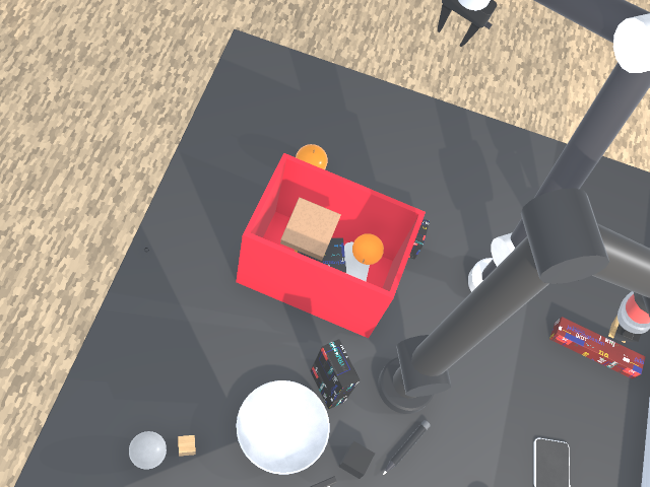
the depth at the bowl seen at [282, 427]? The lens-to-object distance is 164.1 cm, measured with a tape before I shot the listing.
164.1 cm from the camera.
